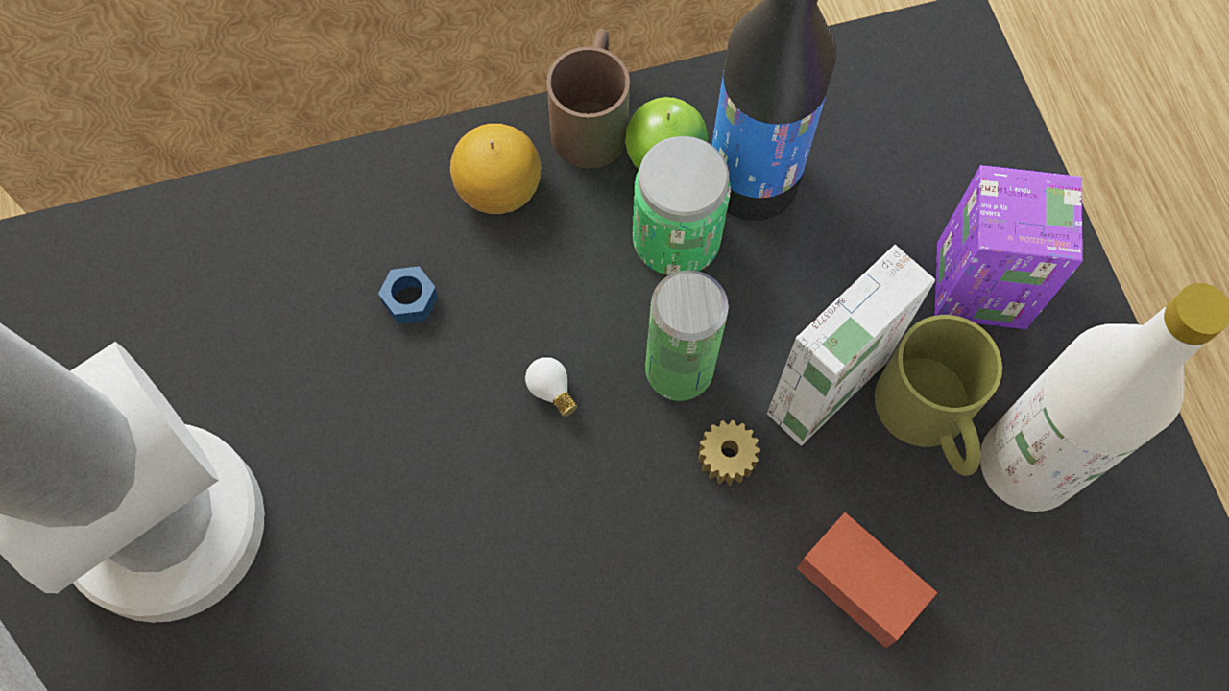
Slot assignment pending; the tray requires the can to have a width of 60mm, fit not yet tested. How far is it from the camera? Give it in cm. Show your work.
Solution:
Real span ≈ 5.0 cm
Endpoints: (648, 332), (720, 338)
Span in pixels = √((720 − 648)² + (338 − 332)²) = 72 px
Focal length ≈ 1260 px
Depth = focal length × real span / span in pixels = 1260 × 5.0 / 72 = 87.5 cm
